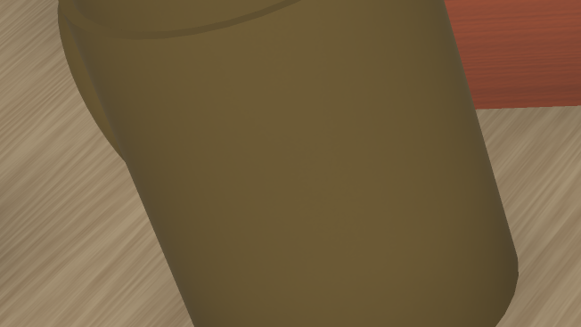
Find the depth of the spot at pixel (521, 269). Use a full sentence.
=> The range from the camera to the spot at pixel (521, 269) is 44 centimeters.
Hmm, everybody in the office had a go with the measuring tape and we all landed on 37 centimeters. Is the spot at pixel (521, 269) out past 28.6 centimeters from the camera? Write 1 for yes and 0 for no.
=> 1
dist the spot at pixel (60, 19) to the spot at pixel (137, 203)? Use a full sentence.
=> The spot at pixel (60, 19) and the spot at pixel (137, 203) are 7 centimeters apart.
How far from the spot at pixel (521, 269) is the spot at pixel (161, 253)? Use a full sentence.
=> Measured point to point, the spot at pixel (161, 253) and the spot at pixel (521, 269) are 9.1 centimeters apart.
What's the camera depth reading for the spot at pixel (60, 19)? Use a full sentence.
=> The camera sees the spot at pixel (60, 19) at a depth of 38.1 centimeters.
